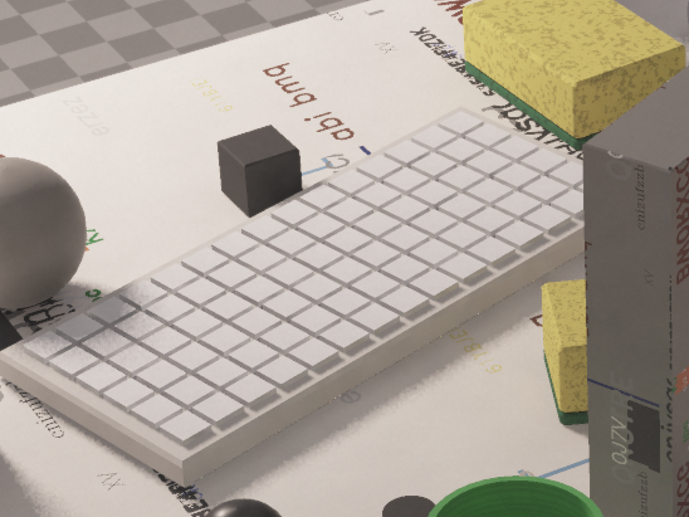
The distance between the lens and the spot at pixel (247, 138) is 151.1 cm.
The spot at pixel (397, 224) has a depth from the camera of 146 cm.
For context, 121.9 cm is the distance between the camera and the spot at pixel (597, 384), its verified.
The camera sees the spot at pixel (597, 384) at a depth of 121.9 cm.
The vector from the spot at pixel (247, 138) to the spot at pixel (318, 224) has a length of 7.2 cm.
